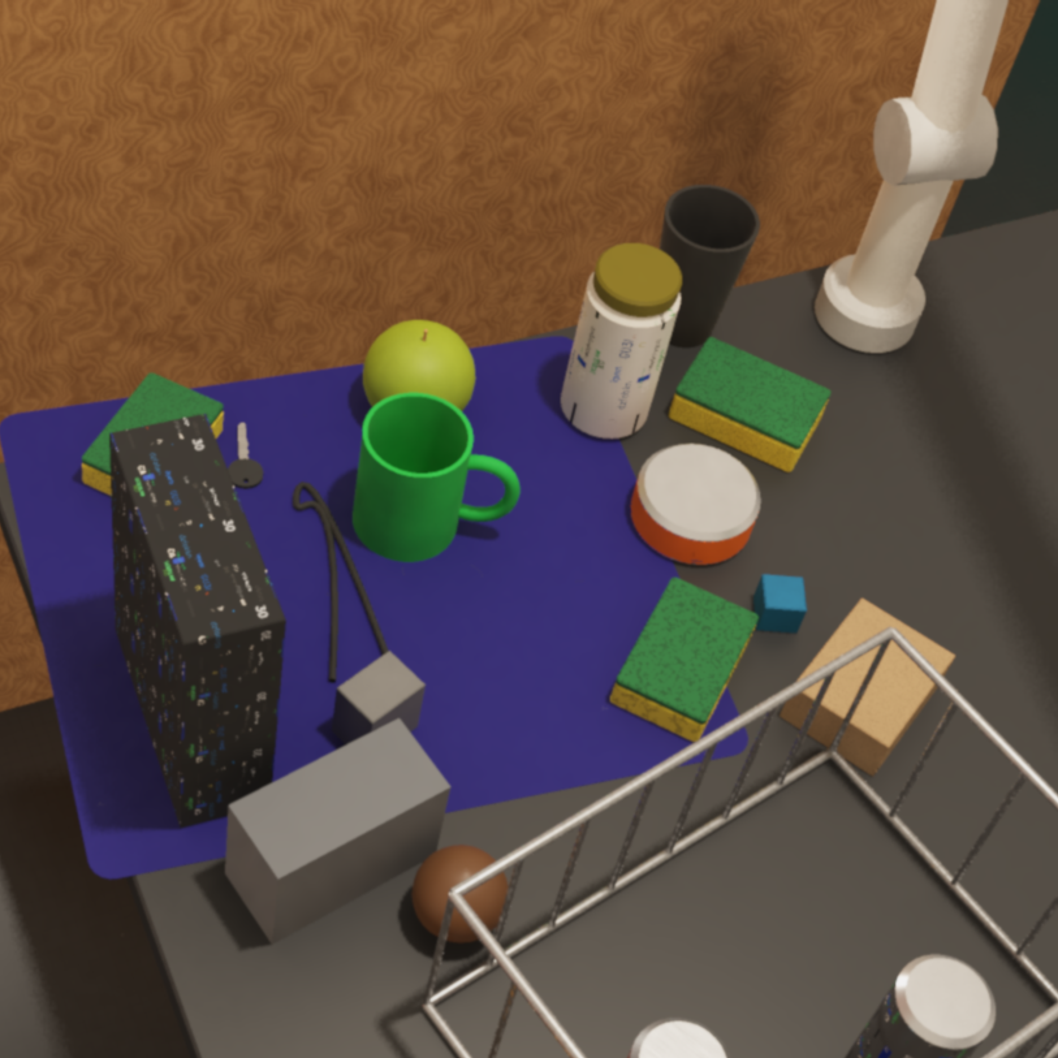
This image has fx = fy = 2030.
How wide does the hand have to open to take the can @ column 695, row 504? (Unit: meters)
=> 0.083
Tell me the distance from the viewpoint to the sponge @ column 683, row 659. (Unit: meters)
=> 1.308
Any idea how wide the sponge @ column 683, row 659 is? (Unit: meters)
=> 0.062
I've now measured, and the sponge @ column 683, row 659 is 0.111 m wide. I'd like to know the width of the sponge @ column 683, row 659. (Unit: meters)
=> 0.111
